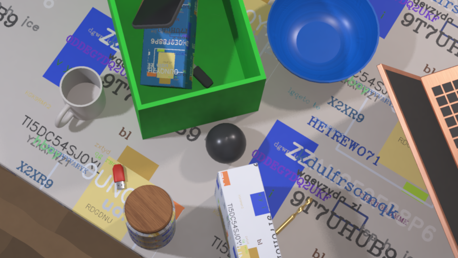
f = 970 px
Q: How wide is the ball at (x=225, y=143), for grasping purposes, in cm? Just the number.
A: 7
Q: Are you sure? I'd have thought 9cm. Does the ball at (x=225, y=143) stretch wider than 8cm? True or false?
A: False
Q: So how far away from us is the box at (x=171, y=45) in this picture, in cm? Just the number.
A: 157
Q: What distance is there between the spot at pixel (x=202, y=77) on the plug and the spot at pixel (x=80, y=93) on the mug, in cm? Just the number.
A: 21
